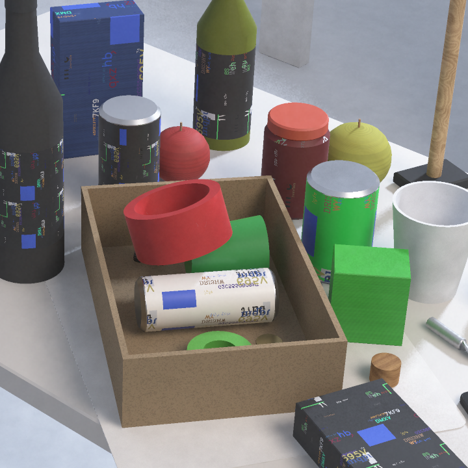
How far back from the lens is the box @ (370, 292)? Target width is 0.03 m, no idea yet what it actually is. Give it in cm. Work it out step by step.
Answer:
True size ≈ 7.5 cm
Edge pixels: (329, 292), (407, 297)
Apparent size = √((407 - 329)² + (297 - 292)²) = 78 px
Focal length ≈ 1480 px
Distance = focal length · true size / apparent size = 1480 · 7.5 / 78 = 142.3 cm
